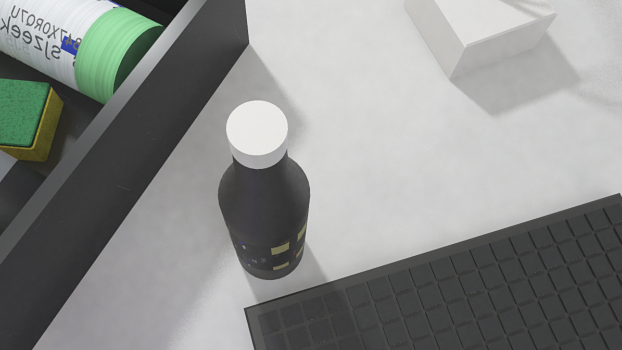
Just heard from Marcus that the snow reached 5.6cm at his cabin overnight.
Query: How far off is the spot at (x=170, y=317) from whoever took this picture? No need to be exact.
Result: Depth: 45cm.
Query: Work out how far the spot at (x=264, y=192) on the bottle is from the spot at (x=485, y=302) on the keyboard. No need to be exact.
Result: It's about 24cm.
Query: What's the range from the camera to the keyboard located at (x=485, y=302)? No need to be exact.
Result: Approximately 45cm.
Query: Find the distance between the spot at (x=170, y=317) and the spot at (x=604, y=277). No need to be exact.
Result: They're about 37cm apart.
